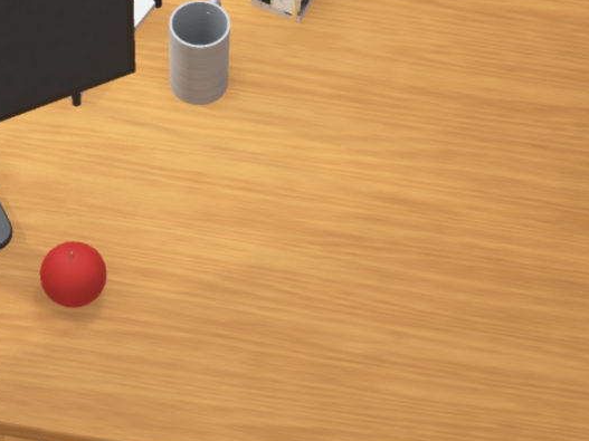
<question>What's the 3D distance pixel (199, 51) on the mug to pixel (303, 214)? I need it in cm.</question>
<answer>22 centimetres</answer>
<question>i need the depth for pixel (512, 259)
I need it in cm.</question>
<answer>233 centimetres</answer>
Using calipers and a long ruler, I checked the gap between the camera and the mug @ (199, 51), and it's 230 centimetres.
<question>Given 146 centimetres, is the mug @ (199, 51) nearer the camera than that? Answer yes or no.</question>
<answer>No</answer>
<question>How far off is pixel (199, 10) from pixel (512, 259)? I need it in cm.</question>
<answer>46 centimetres</answer>
